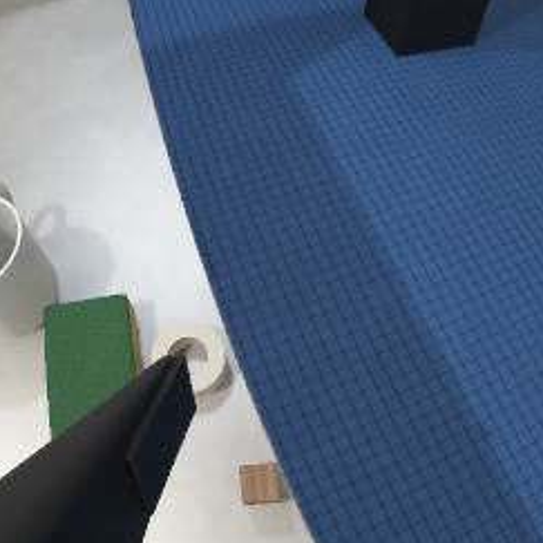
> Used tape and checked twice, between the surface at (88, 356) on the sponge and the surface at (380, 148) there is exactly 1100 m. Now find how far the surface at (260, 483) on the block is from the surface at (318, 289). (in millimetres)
794 mm
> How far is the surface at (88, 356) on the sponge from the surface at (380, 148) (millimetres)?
1100 m can't be right. It looks like about 1075 mm.
